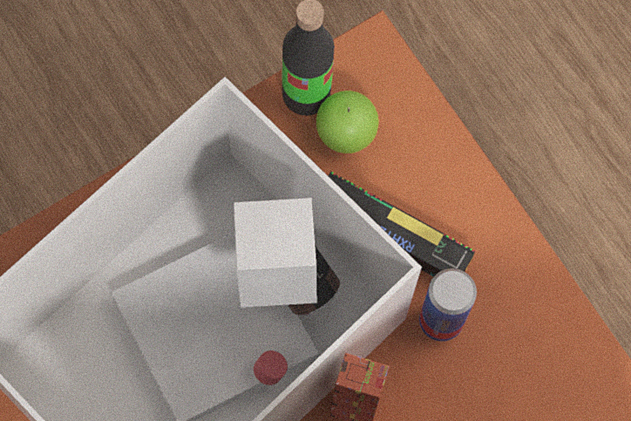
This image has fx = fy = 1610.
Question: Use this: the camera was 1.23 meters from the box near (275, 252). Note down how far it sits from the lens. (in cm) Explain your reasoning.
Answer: Distance from the camera = 123.0 cm (your figure)
So the depth is 123.0 cm.
